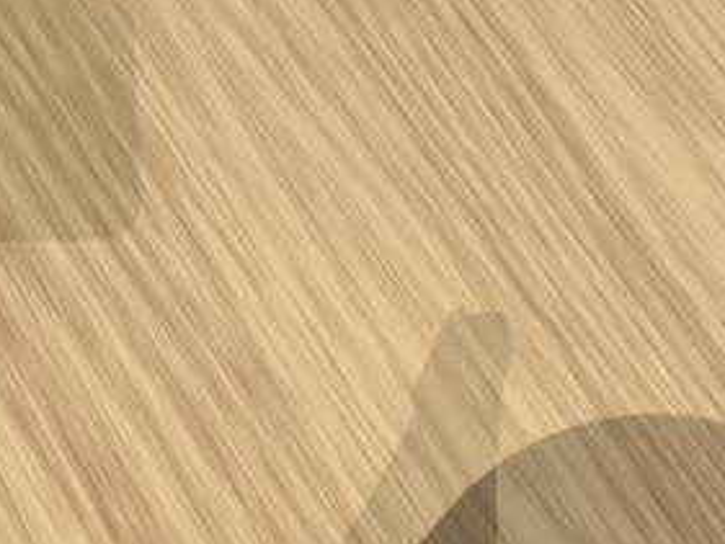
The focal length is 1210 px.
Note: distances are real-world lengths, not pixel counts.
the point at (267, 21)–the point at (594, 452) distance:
0.11 meters
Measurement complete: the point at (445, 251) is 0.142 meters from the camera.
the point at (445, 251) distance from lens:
0.142 meters
